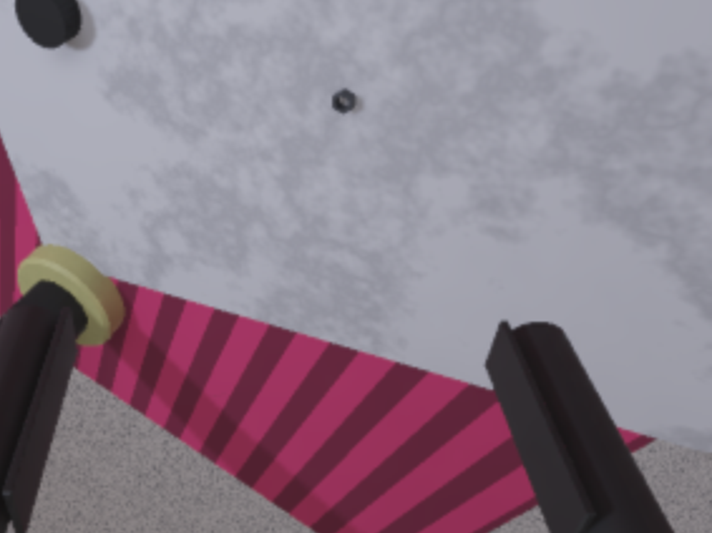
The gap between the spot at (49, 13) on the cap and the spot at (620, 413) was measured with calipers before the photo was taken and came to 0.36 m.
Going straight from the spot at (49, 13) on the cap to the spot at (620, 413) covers 0.36 m.
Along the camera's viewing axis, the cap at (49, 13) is 0.308 m out.
